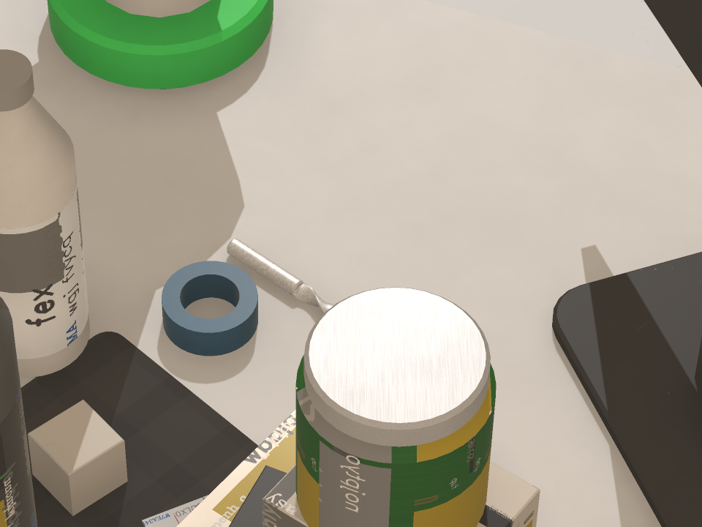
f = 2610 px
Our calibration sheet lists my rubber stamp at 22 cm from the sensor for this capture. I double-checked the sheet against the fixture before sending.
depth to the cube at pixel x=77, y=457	130.5 cm
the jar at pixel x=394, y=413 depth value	106.8 cm
